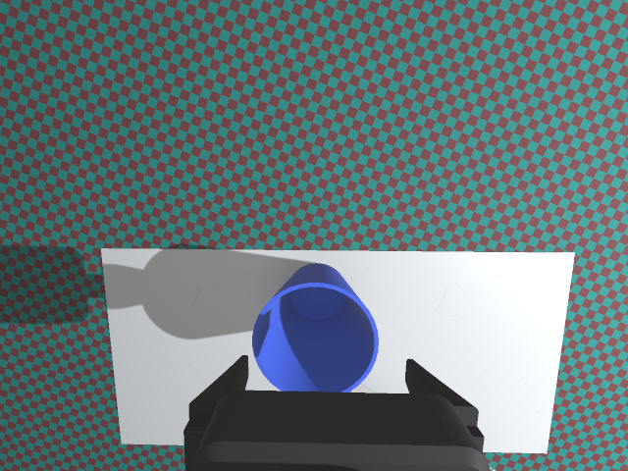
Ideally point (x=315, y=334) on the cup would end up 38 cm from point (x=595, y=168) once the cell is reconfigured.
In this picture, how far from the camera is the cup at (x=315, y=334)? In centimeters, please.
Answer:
30.1 cm.
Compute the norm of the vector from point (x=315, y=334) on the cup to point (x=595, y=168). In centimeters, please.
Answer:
31.2 cm.
